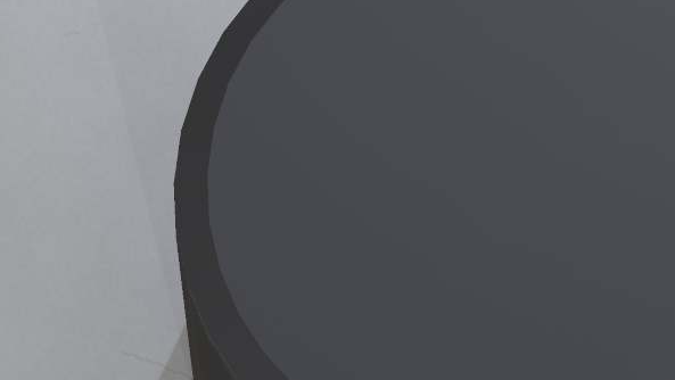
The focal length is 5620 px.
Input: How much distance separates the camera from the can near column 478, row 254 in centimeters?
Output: ~66.2 cm
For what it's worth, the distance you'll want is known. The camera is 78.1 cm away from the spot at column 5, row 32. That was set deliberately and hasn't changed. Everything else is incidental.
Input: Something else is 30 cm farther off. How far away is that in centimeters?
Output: 108.1 cm
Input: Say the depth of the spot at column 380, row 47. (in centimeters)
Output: ~66.7 cm
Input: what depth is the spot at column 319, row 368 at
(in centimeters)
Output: ~65.8 cm
